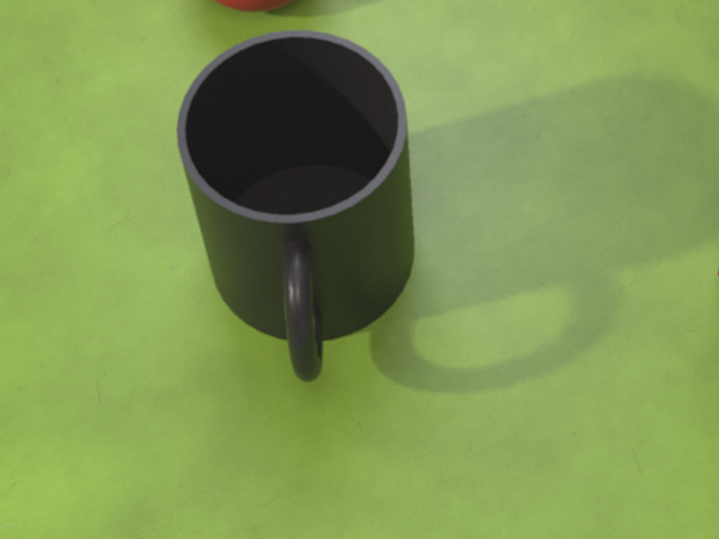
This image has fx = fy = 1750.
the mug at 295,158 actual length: 4.8 in.
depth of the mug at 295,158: 28.3 in.
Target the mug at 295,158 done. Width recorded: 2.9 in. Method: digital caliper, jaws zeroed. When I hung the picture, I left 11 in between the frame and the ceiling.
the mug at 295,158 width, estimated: 2.9 in.
